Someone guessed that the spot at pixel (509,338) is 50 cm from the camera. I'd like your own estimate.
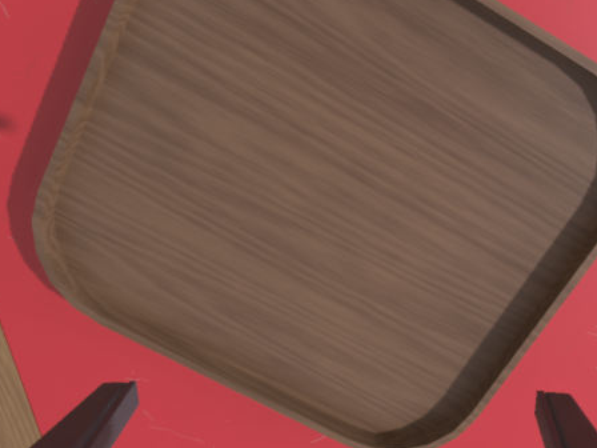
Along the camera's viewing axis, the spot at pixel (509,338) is 23 cm out.
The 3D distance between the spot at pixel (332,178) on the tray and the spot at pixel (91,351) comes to 11 cm.
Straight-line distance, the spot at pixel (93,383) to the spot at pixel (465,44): 18 cm.
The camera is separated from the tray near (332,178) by 22 cm.
